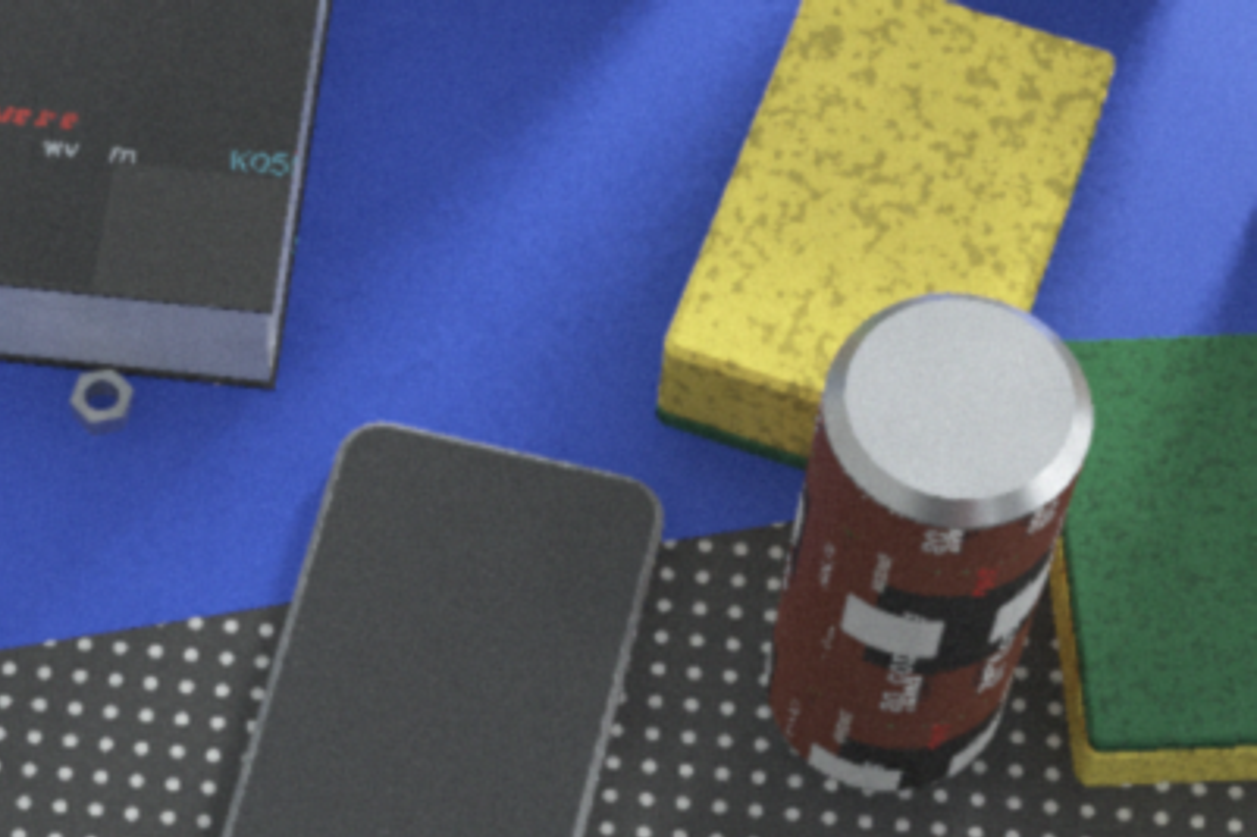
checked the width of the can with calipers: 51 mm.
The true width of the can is 51 mm.
